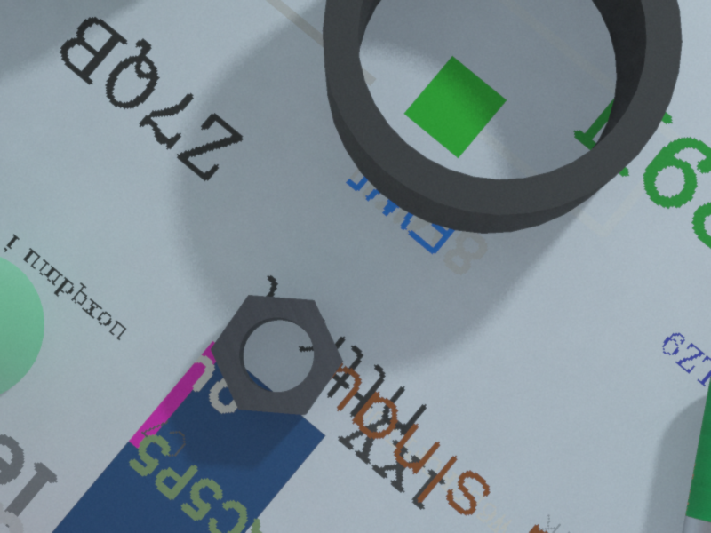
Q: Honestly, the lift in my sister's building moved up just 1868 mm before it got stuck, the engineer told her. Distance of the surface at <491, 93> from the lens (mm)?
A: 459 mm
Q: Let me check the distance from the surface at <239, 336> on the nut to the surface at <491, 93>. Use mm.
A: 103 mm
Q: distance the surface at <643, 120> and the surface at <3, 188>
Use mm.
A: 185 mm
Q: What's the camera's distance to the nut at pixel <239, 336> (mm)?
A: 437 mm
